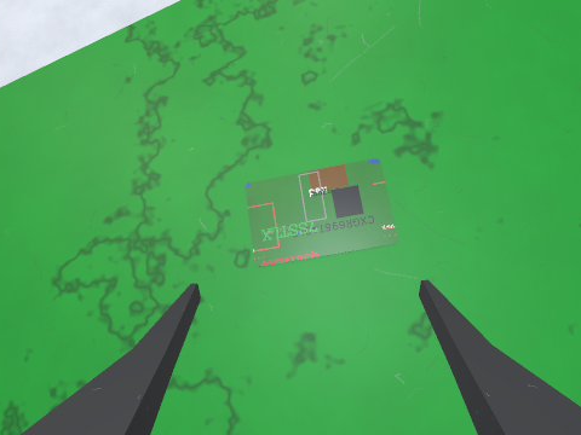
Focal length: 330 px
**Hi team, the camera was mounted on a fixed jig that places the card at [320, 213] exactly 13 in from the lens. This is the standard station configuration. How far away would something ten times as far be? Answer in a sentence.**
It works out to 130 in.

